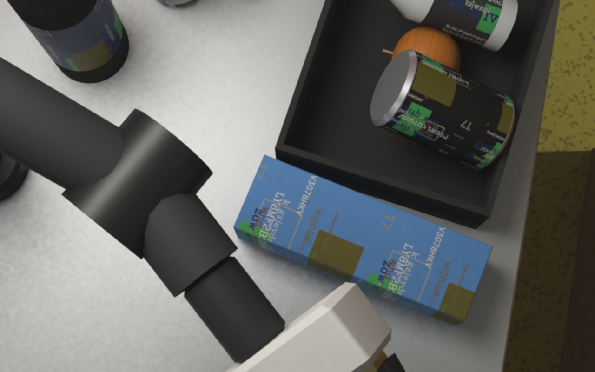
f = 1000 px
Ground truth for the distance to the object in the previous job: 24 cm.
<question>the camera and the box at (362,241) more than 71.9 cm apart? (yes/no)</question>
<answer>yes</answer>
